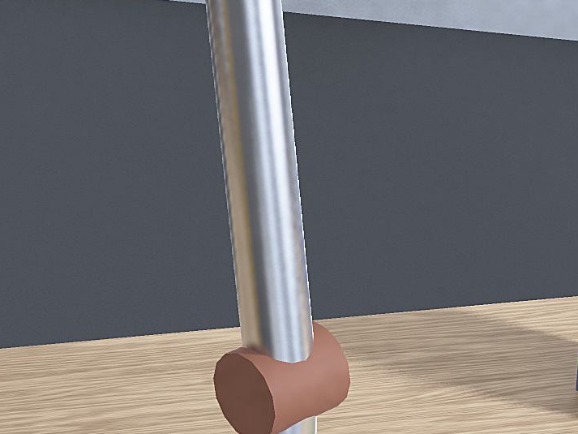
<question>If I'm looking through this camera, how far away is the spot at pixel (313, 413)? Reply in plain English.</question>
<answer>1.4 m from the camera.</answer>
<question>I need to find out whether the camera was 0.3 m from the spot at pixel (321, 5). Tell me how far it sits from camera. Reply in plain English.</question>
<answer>Looks like 4.6 m.</answer>
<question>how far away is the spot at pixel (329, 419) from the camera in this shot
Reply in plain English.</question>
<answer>The spot at pixel (329, 419) sits about 1.7 m away.</answer>
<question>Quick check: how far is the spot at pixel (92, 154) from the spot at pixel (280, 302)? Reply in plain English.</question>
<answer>Close to 2.7 m.</answer>
